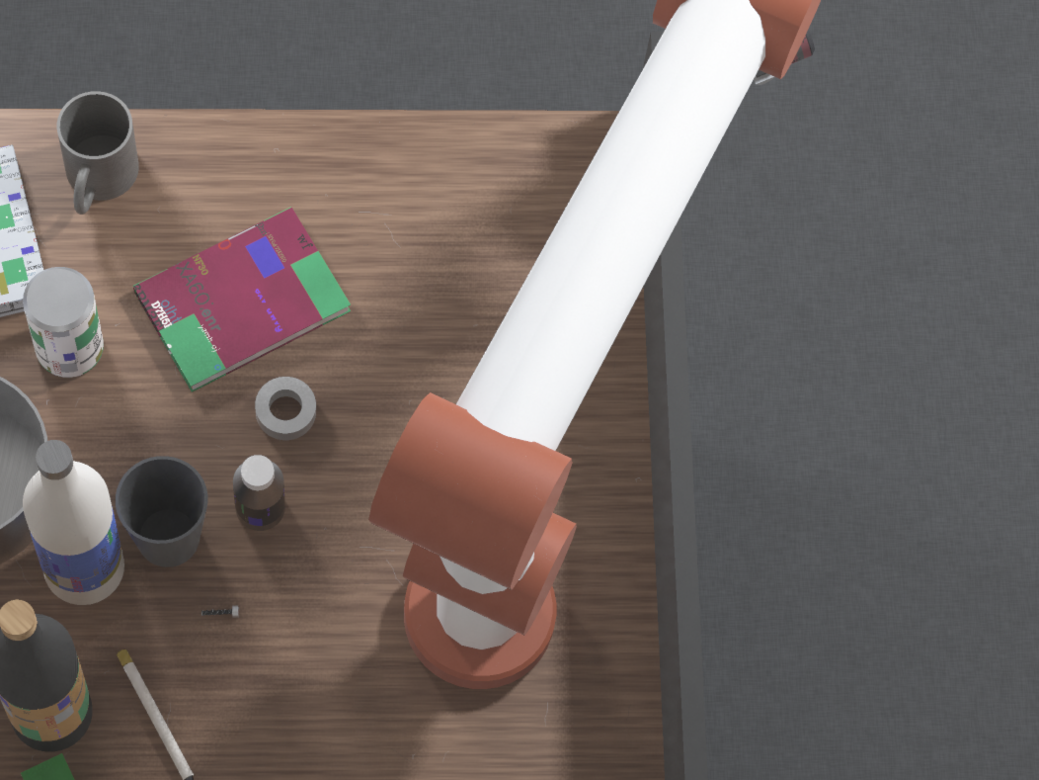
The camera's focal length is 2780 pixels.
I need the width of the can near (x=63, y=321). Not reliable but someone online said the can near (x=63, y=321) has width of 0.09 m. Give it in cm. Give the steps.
Depth ≈ 257.9 cm
Edge pixels: (29, 331), (97, 313)
Size in the image = sqrt((97 - 29)^2 + (331 - 313)^2) = 70 px
True size = depth * size in the image / focal length = 257.9 * 70 / 2780 = 6.5 cm
